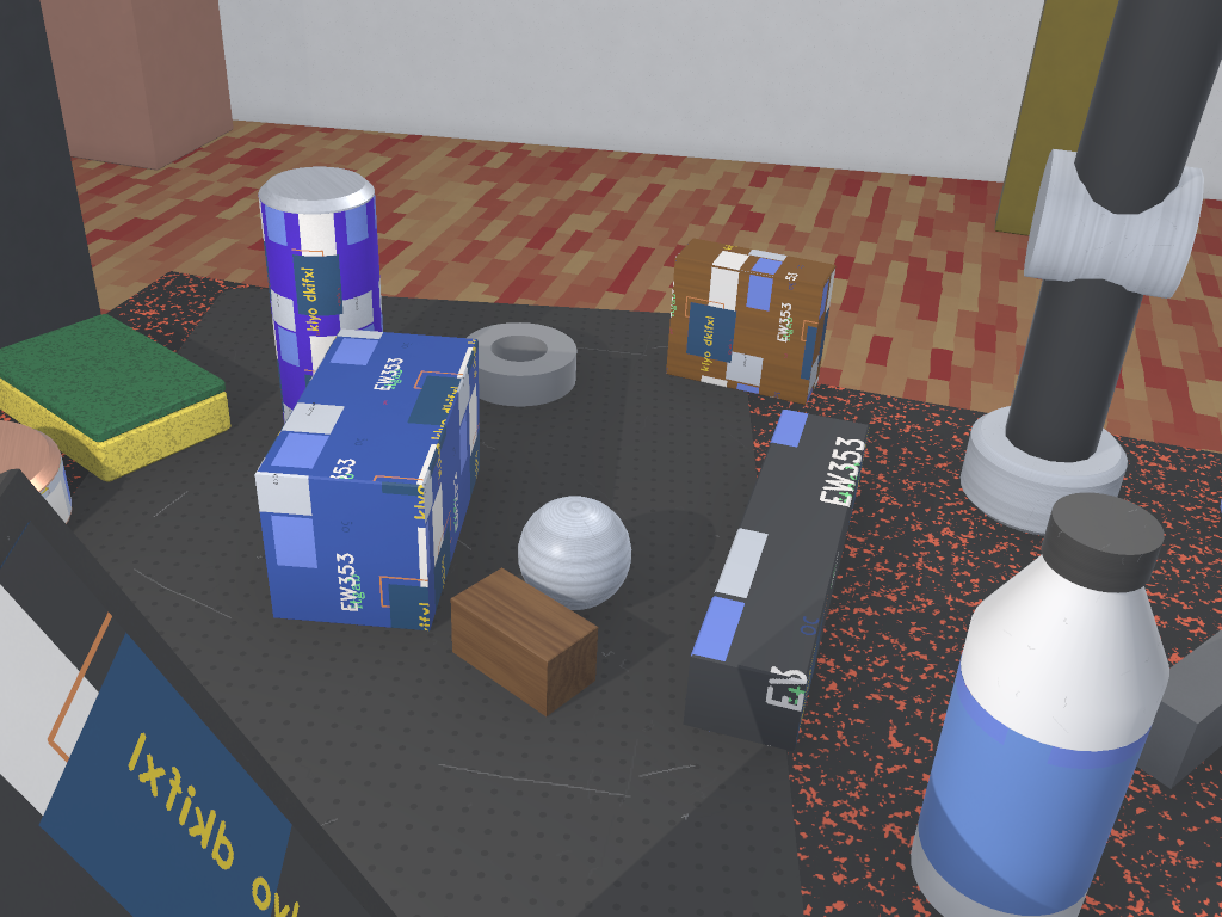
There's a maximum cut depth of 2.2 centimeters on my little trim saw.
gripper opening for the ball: 4.7 centimeters
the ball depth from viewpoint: 49.9 centimeters
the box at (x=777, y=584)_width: 4.3 centimeters
